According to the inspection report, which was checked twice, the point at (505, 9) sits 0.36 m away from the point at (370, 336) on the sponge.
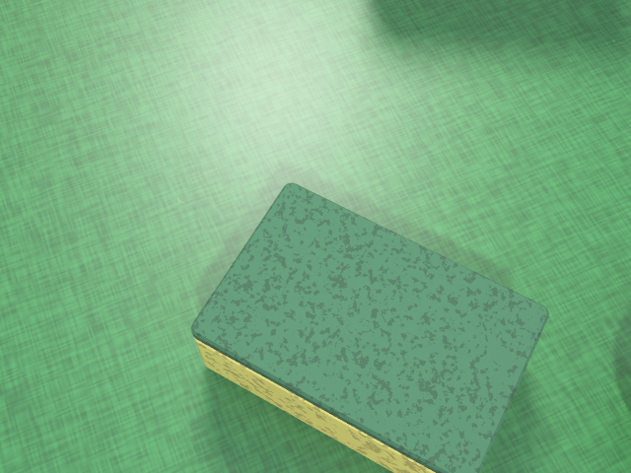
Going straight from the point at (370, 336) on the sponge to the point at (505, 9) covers 0.36 m.
